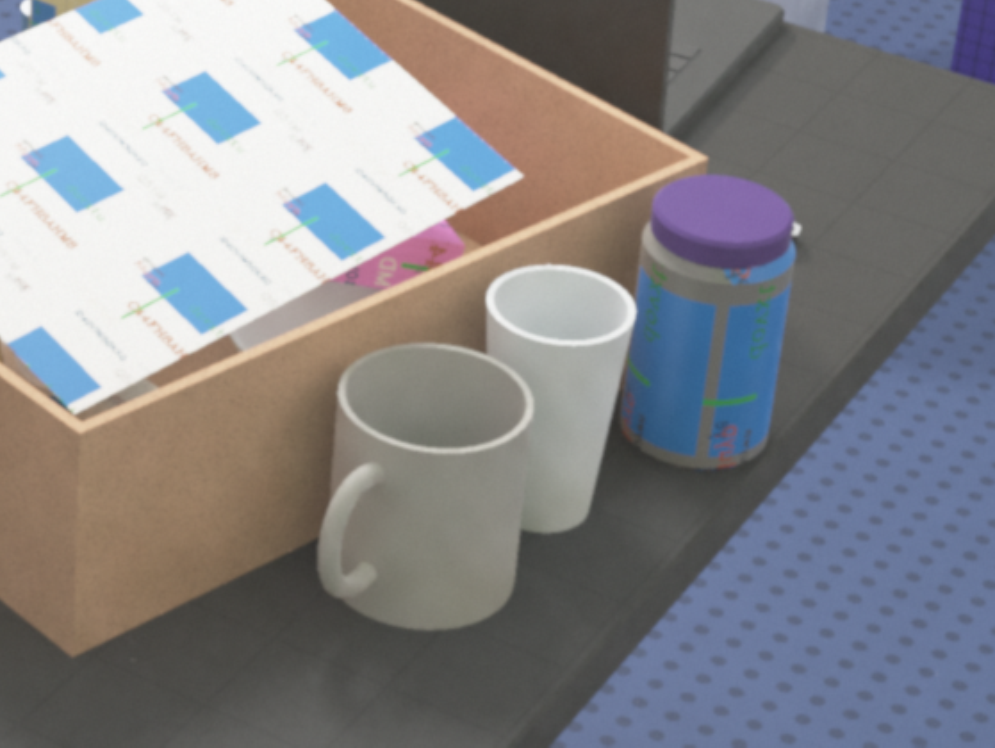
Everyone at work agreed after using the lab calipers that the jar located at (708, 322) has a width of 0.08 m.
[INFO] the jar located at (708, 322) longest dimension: 0.16 m
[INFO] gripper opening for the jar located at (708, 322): 0.08 m
